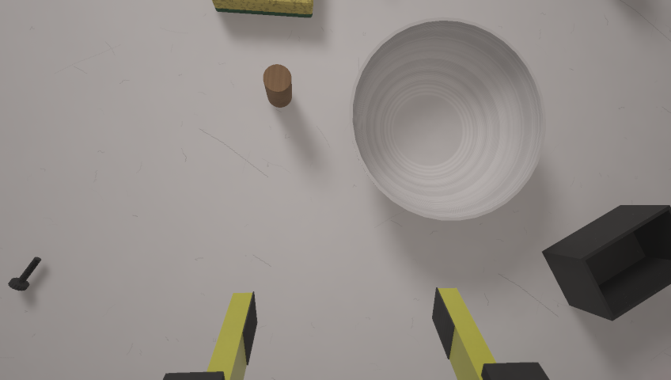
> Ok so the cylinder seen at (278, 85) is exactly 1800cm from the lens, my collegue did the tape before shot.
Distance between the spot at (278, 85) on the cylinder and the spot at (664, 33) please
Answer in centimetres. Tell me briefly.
Roughly 44.7cm in a straight line.
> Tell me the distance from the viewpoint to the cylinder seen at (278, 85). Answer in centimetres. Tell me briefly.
About 31.8cm, going by the photo. Is 1800cm a typo?
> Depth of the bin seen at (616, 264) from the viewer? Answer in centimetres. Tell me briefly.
Depth: 39.9cm.
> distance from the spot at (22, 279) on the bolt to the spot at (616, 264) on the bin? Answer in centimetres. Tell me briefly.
They're about 58.9cm apart.
